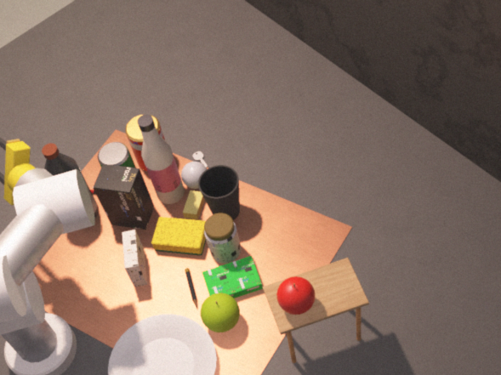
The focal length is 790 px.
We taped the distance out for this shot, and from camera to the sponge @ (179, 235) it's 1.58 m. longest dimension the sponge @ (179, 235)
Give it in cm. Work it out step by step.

Depth ≈ 158.0 cm (given)
Opposite edges: (154, 233), (205, 238)
Apparent span = √((205 − 154)² + (238 − 233)²) = 51 px
Actual span = depth × apparent span ÷ focal length = 158.0 × 51 ÷ 790 = 10.2 cm
